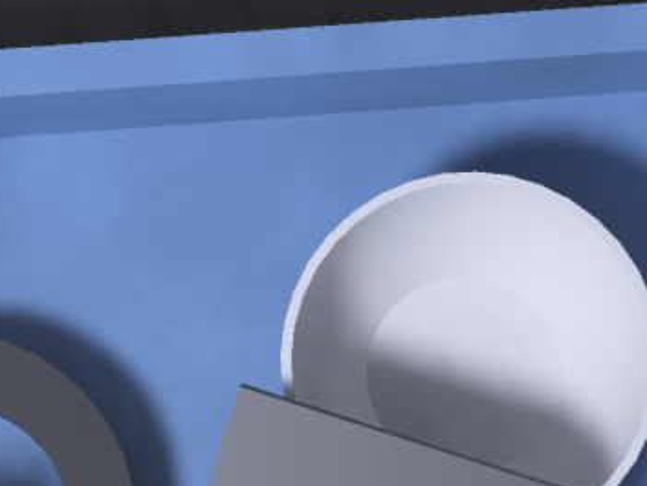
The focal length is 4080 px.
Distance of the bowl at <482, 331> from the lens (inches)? 48.3
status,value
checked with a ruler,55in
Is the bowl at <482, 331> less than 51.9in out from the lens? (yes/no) no
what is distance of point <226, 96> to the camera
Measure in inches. 53.5
